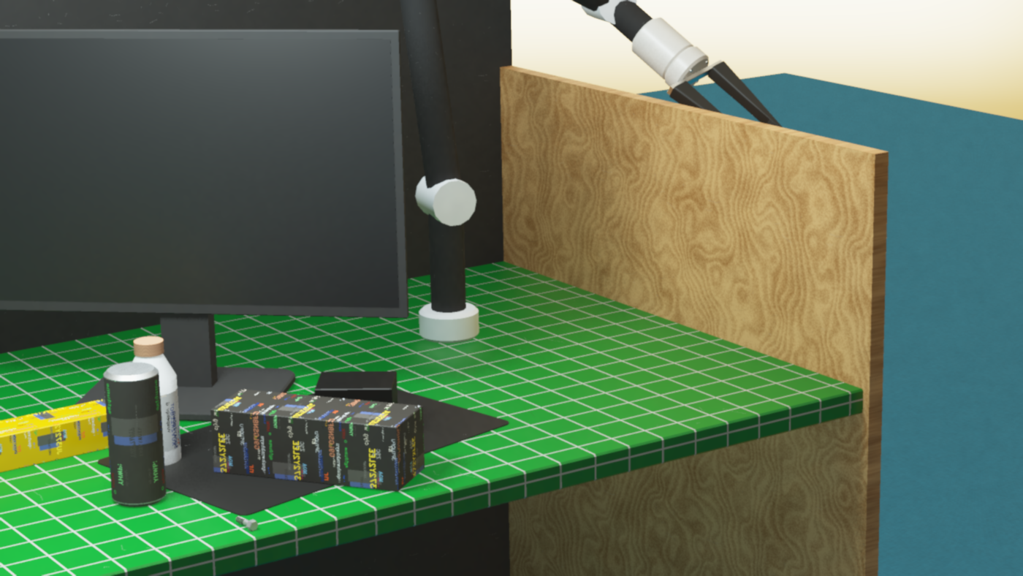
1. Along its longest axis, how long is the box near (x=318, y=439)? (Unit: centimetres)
21 centimeters
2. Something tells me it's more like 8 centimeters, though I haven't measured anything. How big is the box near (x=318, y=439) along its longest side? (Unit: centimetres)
21 centimeters
